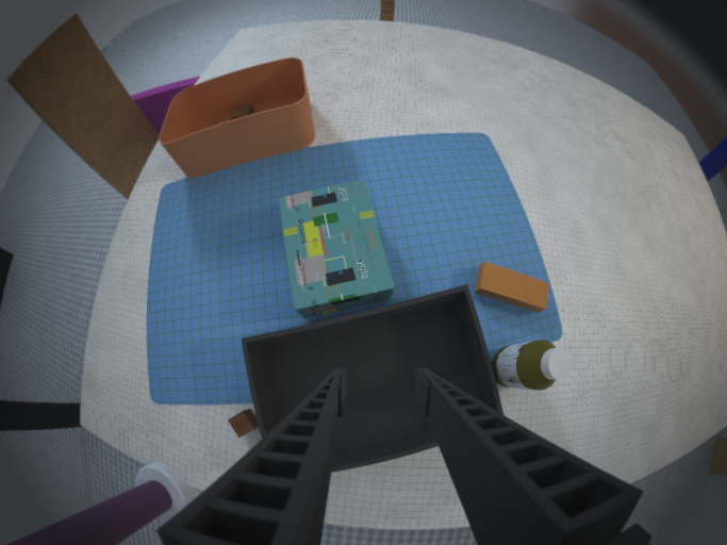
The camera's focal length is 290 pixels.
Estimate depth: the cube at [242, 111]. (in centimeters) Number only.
40.4
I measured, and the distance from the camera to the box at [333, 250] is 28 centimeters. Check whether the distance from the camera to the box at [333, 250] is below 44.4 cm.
Yes.
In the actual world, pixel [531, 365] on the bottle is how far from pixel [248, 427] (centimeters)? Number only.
28
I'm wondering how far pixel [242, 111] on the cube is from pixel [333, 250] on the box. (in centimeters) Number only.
30
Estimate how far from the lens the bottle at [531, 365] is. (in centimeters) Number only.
21.7
